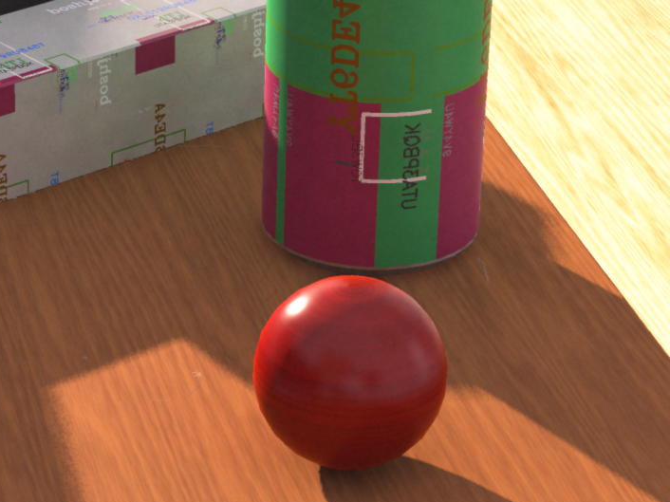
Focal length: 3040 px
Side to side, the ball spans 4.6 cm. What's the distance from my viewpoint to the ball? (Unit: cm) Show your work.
True span ≈ 4.6 cm, as given
Opposite edges: (258, 403), (441, 342)
Span in the image = √((441 - 258)² + (403 - 342)²) = 193 px
Distance from the camera = focal length · true span / span in the image = 3040 · 4.6 / 193 = 72.5 cm
